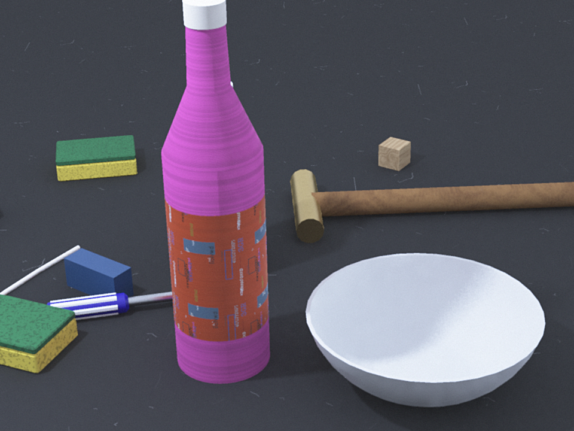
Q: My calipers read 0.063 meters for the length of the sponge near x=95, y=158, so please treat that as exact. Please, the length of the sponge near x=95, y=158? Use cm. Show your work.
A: Physical size = 6.3 cm, as given
No estimate is needed, so the answer is 6.3 cm.
